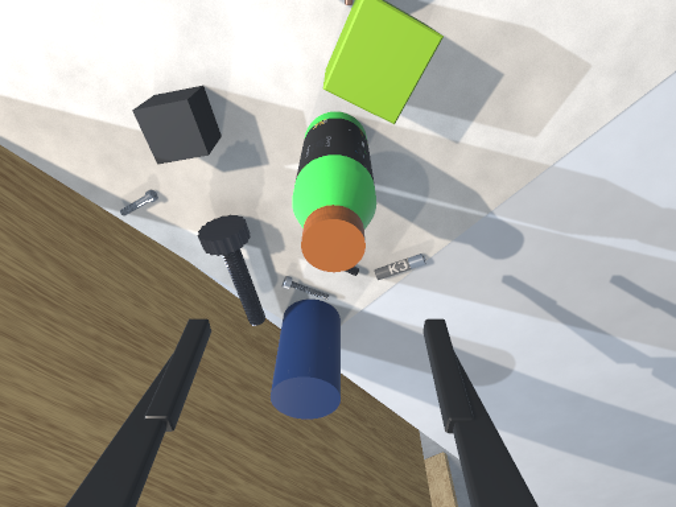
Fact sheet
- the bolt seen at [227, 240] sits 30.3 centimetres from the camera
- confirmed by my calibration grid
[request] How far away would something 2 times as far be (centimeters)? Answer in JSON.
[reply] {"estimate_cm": 60.6}
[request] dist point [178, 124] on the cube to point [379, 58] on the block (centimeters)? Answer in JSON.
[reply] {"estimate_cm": 12.9}
